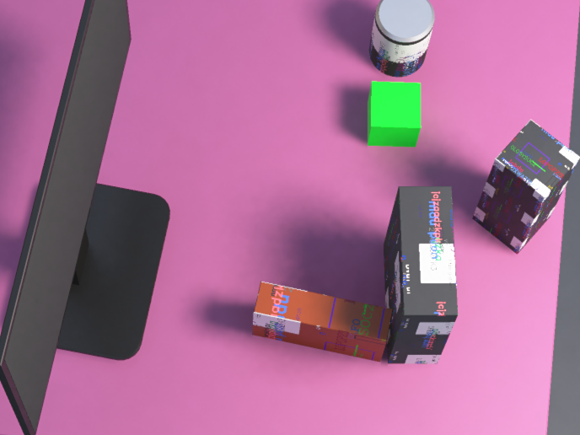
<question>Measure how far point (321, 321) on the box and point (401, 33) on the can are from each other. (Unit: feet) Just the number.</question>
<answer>1.3</answer>
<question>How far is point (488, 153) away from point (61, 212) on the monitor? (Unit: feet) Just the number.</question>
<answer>2.1</answer>
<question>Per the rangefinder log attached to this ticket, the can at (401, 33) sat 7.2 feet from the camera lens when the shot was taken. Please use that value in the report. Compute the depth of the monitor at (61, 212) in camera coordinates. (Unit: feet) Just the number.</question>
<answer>6.1</answer>
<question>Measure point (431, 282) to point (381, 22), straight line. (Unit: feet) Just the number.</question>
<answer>1.3</answer>
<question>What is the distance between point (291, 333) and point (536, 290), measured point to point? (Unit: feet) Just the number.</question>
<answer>1</answer>
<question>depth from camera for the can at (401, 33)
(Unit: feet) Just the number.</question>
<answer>7.2</answer>
